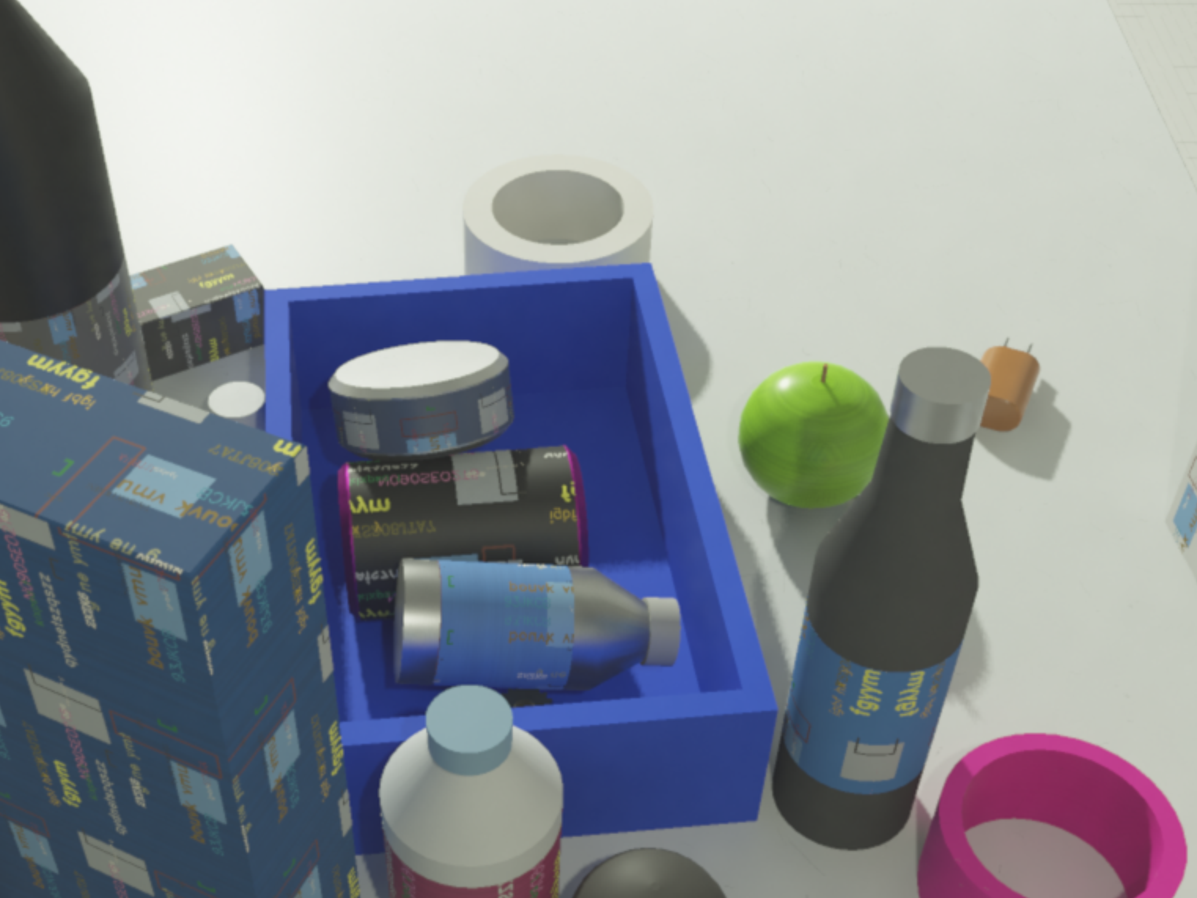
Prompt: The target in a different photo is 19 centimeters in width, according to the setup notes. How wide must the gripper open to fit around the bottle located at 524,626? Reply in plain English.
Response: The width of the bottle located at 524,626 is 5.2 centimeters.

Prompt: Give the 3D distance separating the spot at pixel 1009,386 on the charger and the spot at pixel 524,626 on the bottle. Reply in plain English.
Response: The spot at pixel 1009,386 on the charger and the spot at pixel 524,626 on the bottle are 33.5 centimeters apart.

